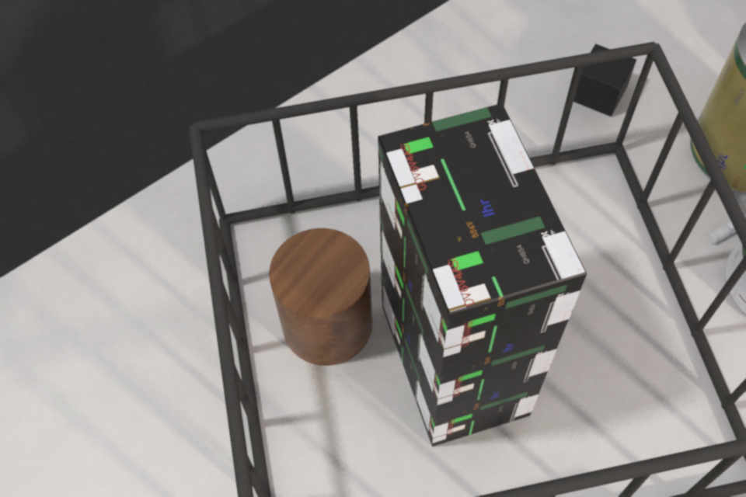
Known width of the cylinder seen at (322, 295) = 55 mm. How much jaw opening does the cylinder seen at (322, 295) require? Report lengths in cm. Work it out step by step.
True size ≈ 5.5 cm, as given
Answer: 5.5 cm
